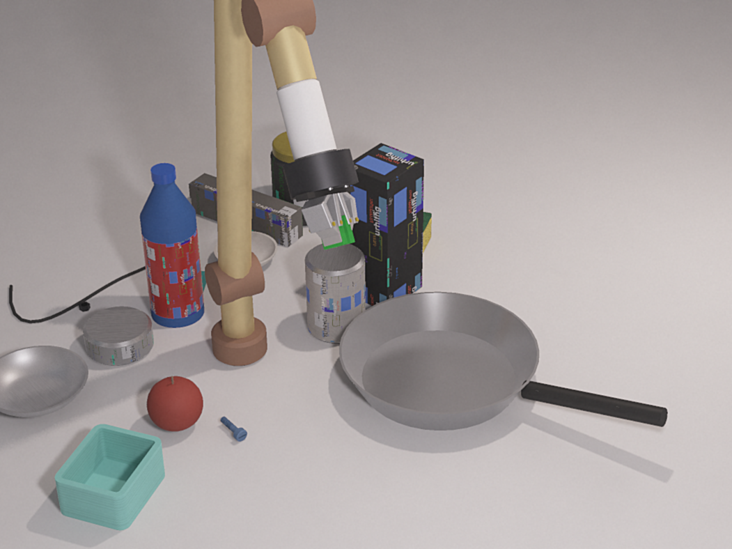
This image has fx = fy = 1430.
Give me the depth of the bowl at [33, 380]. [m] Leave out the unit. 1.7
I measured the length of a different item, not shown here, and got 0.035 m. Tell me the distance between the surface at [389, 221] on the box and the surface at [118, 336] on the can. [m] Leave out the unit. 0.4
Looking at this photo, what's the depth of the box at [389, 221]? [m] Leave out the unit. 1.8
